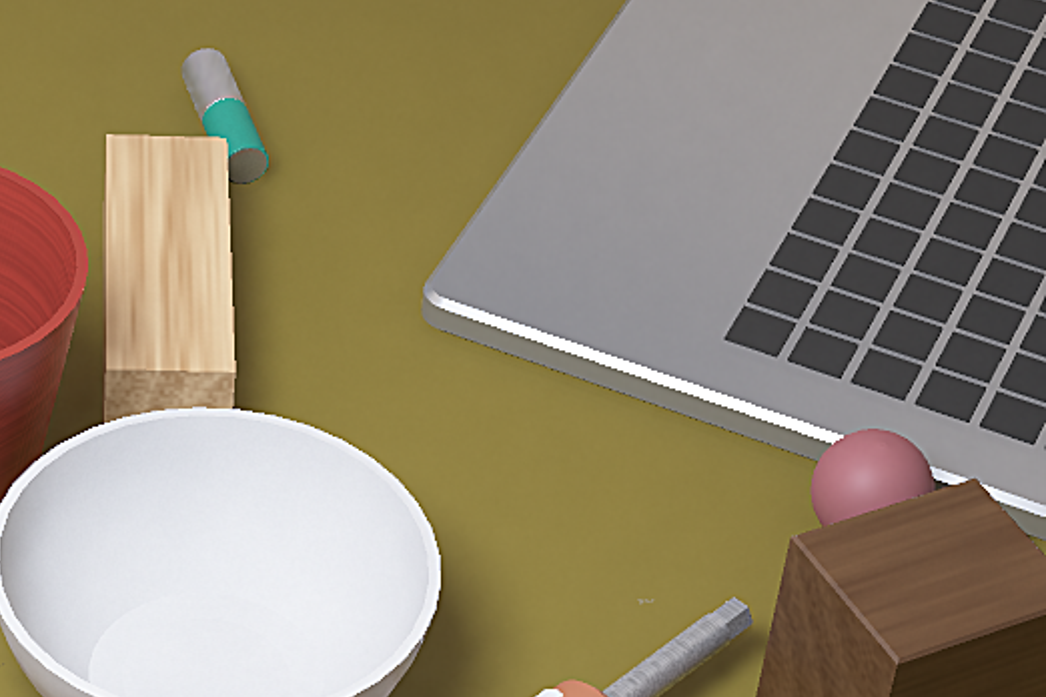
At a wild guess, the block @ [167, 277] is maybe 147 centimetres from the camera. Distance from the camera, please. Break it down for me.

True size ≈ 3.6 cm
Opposite edges: (103, 279), (231, 279)
Size in pixels = 231 - 103 = 128 px
Focal length ≈ 3710 px
Depth = focal length × true size / size in pixels = 3710 × 3.6 / 128 = 104.3 cm
